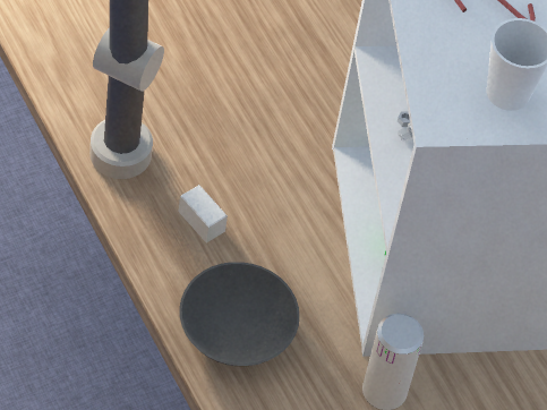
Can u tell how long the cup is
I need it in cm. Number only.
10
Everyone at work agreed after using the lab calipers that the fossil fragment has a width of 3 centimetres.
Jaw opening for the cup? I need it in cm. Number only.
6
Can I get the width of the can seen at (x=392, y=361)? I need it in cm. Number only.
5
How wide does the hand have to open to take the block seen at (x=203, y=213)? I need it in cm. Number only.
4
